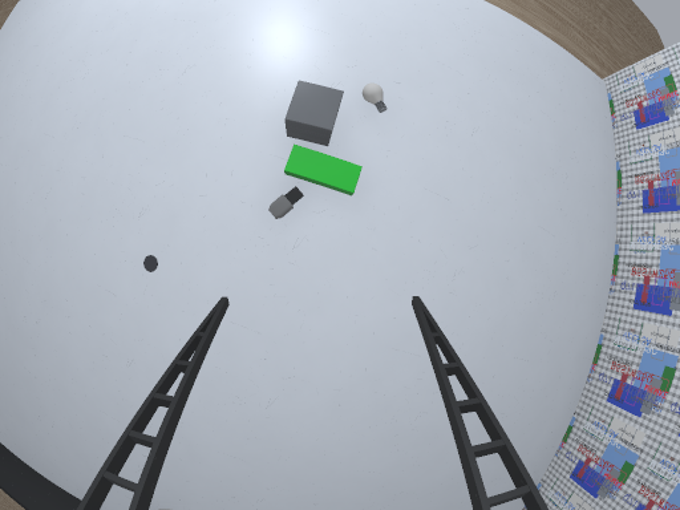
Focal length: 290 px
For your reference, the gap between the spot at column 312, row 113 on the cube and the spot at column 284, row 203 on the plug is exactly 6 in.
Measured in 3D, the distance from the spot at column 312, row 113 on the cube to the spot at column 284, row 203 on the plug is 6 in.
